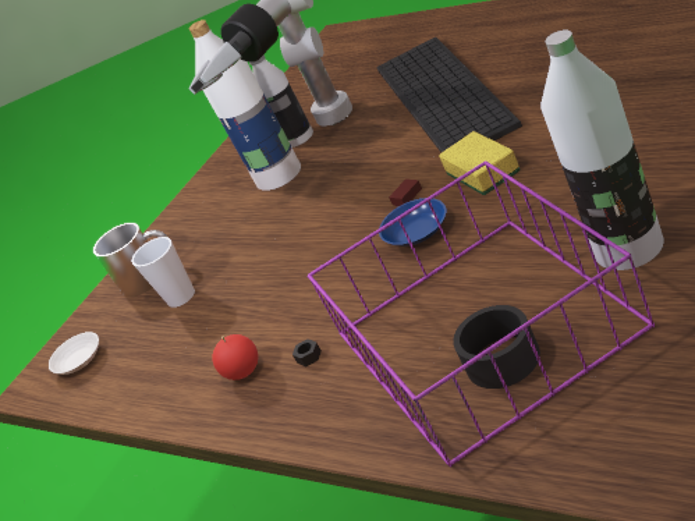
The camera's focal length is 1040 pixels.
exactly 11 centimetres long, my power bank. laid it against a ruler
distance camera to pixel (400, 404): 126.1 centimetres.
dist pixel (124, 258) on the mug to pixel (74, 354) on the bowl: 17.2 centimetres.
